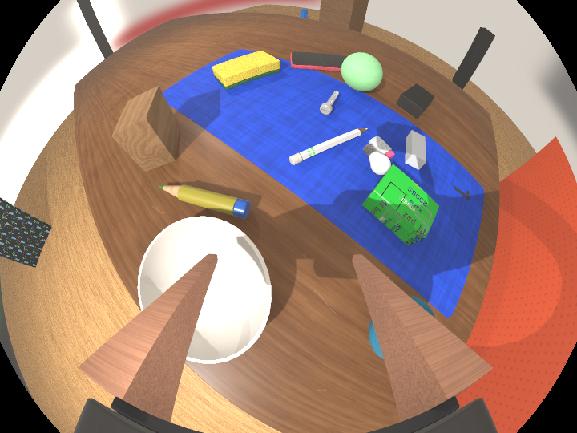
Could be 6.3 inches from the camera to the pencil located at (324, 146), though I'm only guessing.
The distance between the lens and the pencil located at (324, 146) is 7.9 inches.
